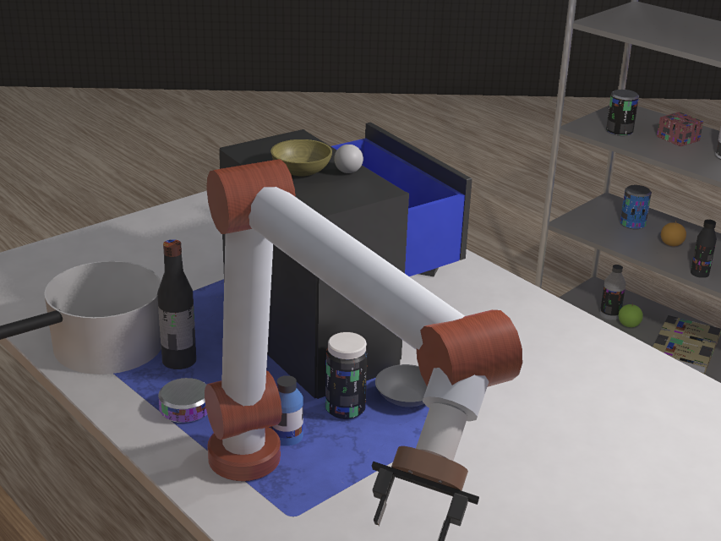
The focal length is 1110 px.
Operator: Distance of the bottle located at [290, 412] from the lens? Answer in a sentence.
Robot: Relative to the camera, the bottle located at [290, 412] sits at a depth of 1.72 meters.
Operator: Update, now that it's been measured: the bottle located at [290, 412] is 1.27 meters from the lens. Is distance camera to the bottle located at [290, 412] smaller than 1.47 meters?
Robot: Yep
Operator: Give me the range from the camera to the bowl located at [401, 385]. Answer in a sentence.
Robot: The camera is separated from the bowl located at [401, 385] by 1.4 meters.
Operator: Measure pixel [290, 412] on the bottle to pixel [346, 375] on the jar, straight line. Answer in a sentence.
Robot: A straight line from pixel [290, 412] on the bottle to pixel [346, 375] on the jar would be 0.08 meters long.
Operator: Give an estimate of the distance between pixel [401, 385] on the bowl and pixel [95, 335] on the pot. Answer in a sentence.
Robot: Between pixel [401, 385] on the bowl and pixel [95, 335] on the pot, the distance is 0.39 meters.
